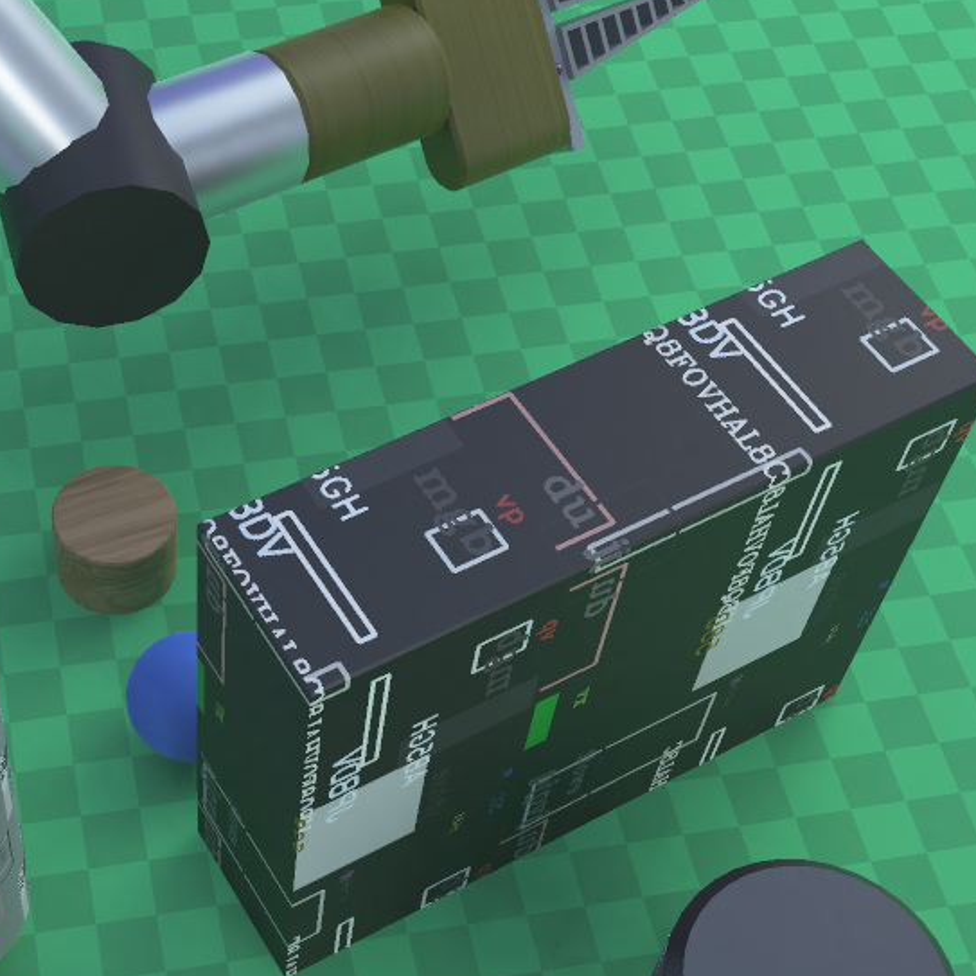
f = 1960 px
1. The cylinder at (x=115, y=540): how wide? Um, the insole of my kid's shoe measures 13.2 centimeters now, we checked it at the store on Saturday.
4 centimeters
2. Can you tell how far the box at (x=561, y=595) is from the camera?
49 centimeters
